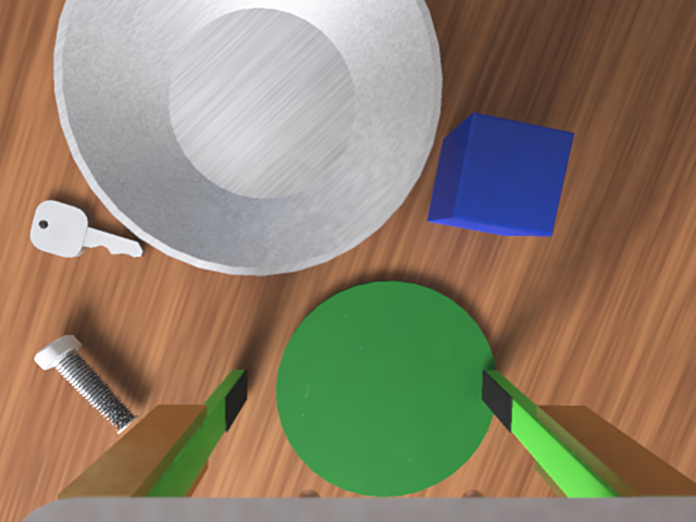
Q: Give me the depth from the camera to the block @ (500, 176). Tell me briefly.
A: 5 inches, roughly.
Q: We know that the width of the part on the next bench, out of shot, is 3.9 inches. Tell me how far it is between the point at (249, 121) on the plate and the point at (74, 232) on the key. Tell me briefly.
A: About 3.6 inches apart.
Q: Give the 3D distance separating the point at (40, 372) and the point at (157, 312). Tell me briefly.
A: Estimated: 2.4 inches.
